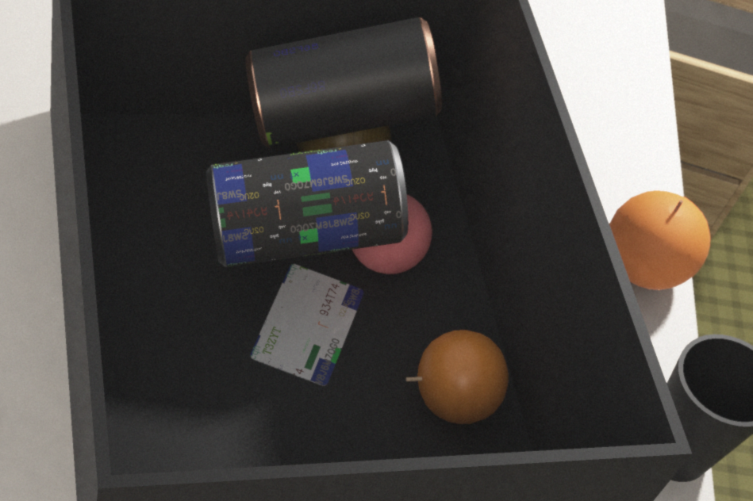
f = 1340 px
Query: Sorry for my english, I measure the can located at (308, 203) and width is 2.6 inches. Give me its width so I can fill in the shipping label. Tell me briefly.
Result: 2.6 inches
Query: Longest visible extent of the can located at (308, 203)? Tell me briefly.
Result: It's 4.9 inches long.
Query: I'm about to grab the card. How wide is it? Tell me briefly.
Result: 2.1 inches wide.
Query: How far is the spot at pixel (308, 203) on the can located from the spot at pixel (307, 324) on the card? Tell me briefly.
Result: Straight line: 4.1 inches.
